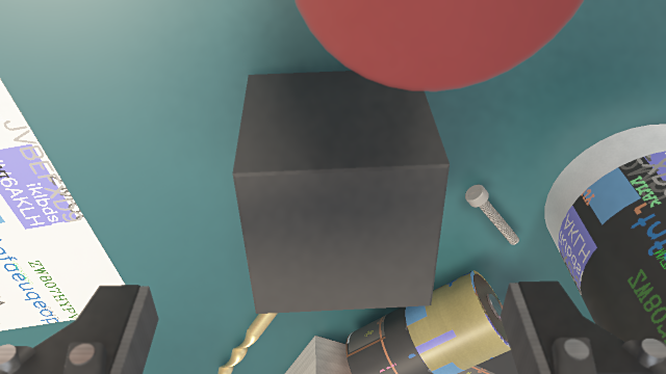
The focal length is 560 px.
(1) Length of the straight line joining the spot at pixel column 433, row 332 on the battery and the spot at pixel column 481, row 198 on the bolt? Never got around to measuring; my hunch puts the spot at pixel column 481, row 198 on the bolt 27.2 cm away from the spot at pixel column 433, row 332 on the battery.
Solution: ~5.6 cm
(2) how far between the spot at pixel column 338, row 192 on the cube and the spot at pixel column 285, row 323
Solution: ~12.7 cm
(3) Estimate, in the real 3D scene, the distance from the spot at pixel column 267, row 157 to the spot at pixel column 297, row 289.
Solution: ~4.2 cm
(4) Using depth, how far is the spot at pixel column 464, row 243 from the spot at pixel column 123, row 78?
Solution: ~13.8 cm
